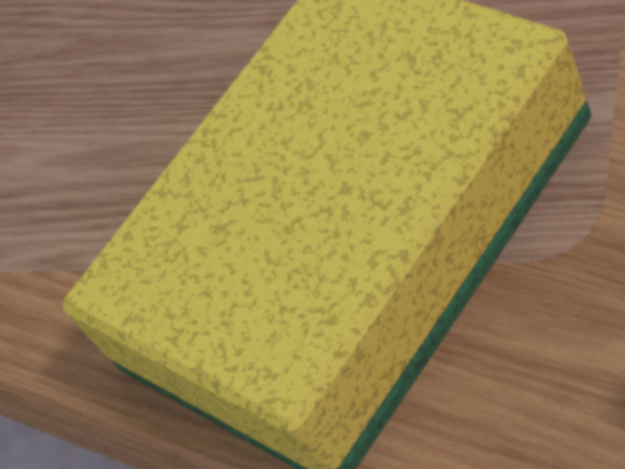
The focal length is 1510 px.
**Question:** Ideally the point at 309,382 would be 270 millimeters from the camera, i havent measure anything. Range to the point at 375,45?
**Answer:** approx. 353 millimeters

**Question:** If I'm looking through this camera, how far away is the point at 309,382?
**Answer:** approx. 308 millimeters

